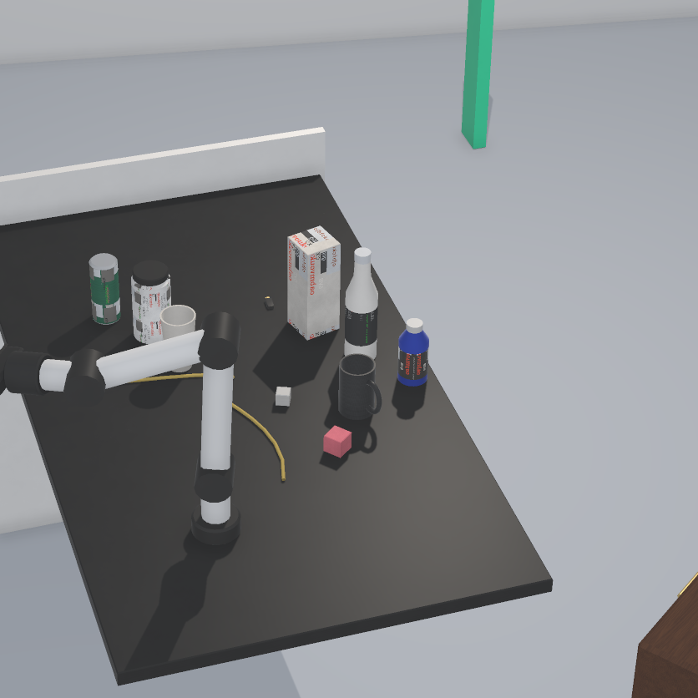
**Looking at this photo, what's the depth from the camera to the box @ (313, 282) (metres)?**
4.14 meters

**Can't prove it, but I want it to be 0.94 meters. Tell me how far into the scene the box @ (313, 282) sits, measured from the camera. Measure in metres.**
4.14 meters

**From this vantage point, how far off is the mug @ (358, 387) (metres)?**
3.98 meters

